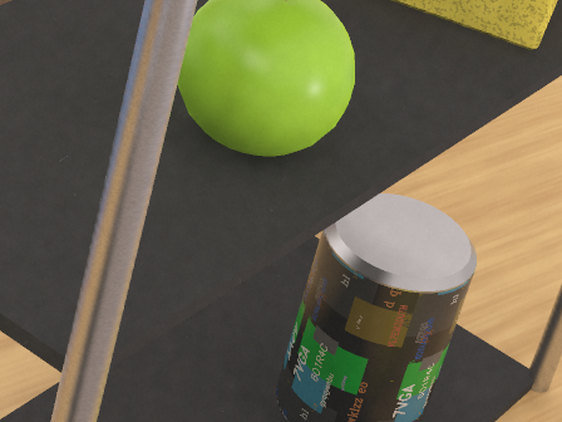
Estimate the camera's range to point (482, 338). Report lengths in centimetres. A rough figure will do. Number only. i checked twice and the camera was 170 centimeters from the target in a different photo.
108
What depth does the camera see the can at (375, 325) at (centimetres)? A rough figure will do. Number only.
92
